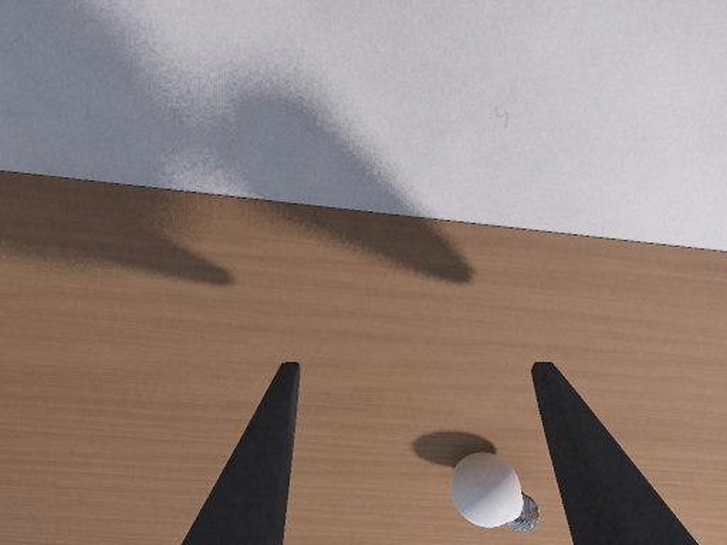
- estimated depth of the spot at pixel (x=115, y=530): 28.8 centimeters
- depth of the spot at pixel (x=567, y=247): 14.1 centimeters
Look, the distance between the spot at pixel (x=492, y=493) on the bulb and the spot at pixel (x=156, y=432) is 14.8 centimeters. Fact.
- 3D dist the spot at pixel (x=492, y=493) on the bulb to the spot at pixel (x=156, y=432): 14.8 centimeters
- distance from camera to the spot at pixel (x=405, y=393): 19.1 centimeters
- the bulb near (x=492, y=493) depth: 20 centimeters
